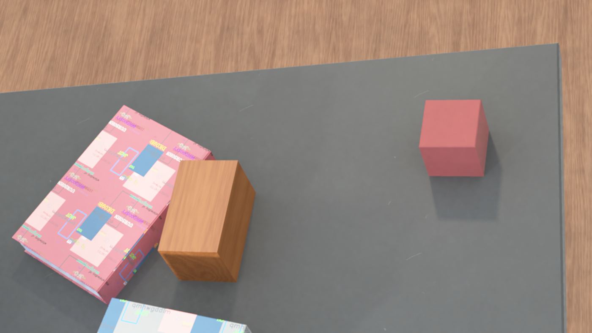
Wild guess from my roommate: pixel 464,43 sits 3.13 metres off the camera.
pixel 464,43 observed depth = 2.29 metres.
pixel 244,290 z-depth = 1.24 metres.
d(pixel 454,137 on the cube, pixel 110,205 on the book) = 0.34 metres.
